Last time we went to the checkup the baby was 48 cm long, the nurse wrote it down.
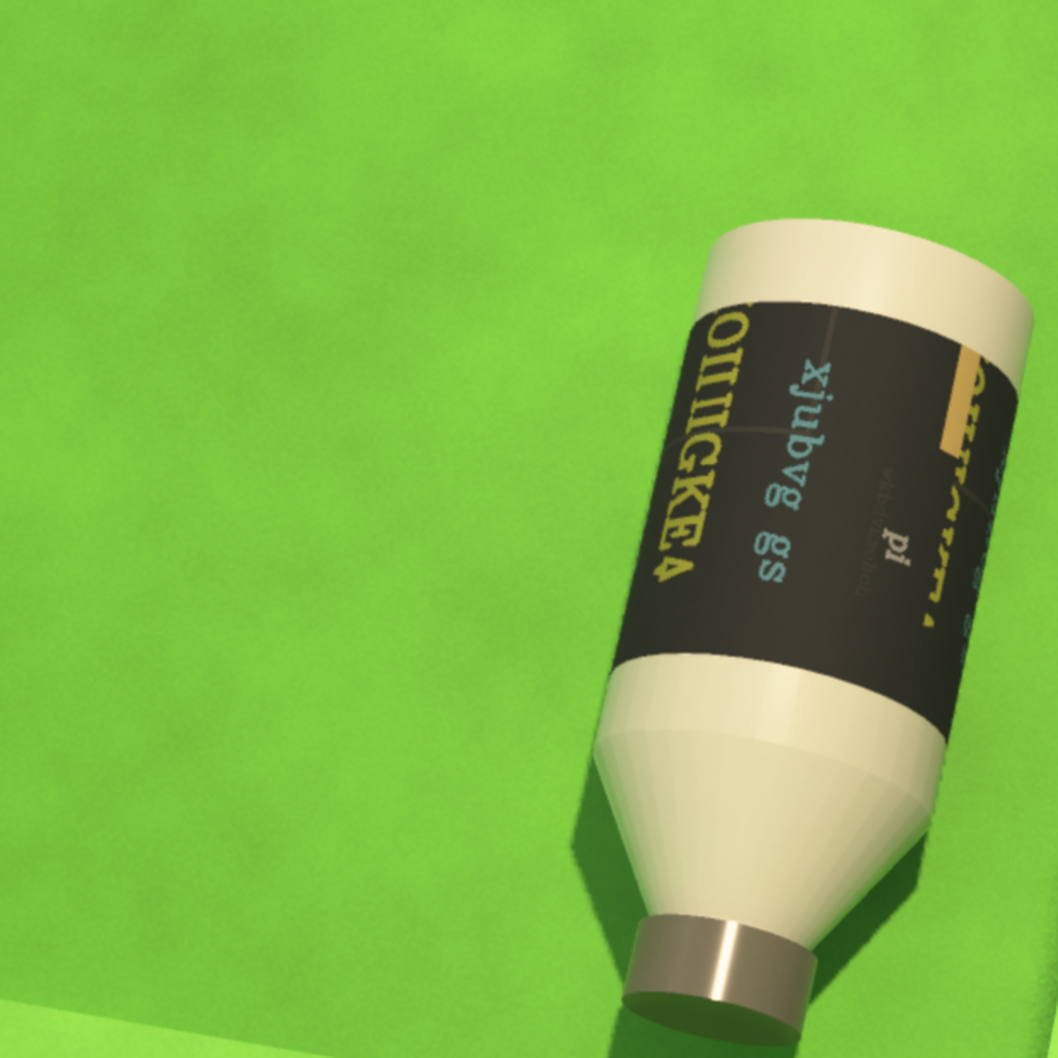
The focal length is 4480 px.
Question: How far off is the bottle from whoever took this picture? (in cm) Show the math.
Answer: Actual size ≈ 5.6 cm
Opposite edges: (629, 596), (962, 670)
Apparent size = √((962 - 629)² + (670 - 596)²) = 341 px
Distance from the camera = focal length × actual size / apparent size = 4480 × 5.6 / 341 = 73.6 cm
